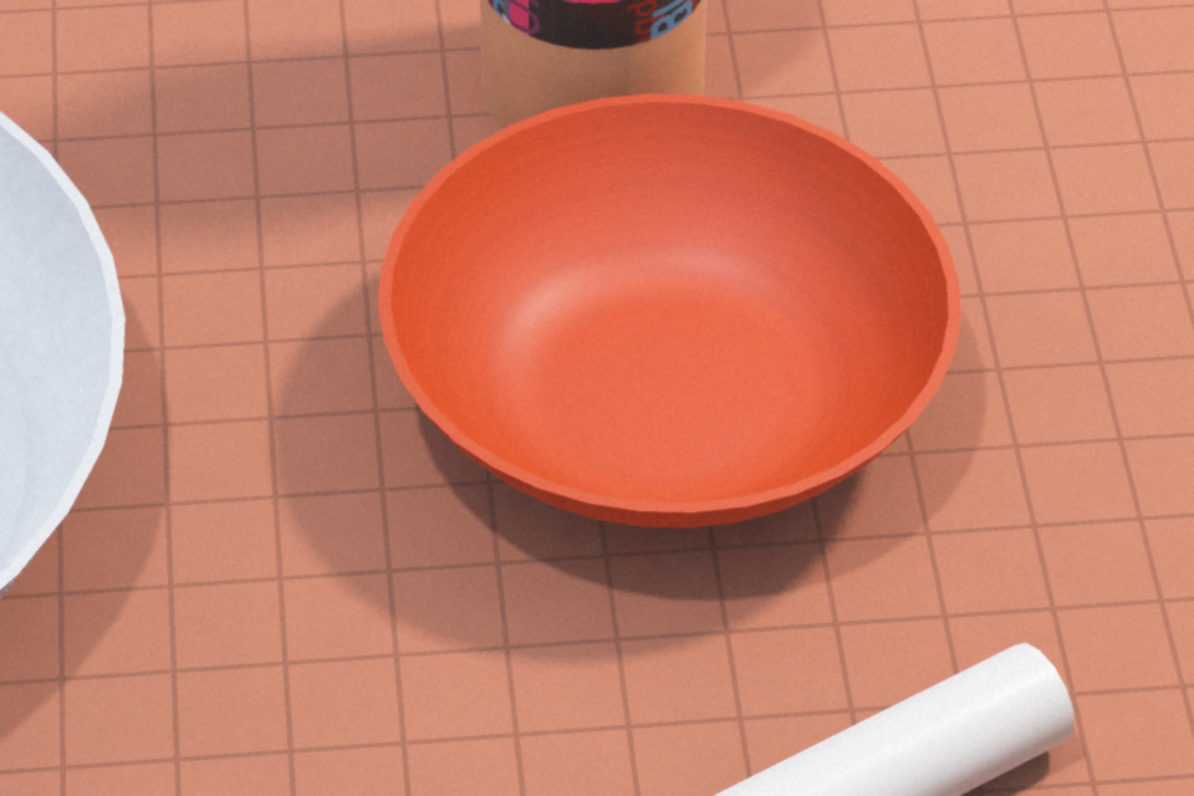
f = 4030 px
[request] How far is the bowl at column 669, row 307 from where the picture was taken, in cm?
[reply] 102.5
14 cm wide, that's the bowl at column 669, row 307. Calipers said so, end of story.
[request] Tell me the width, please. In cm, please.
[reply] 14
